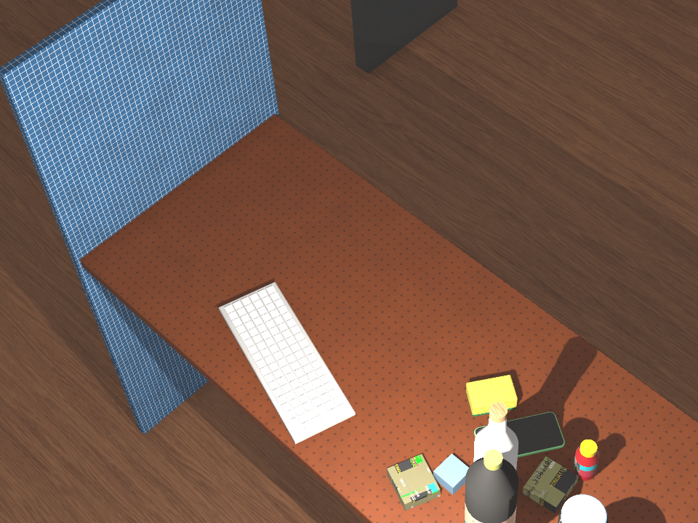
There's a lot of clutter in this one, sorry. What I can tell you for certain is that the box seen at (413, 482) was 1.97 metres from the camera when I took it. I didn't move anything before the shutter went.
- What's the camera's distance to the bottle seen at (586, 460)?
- 1.94 metres from the camera.
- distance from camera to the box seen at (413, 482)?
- That's 1.97 metres.
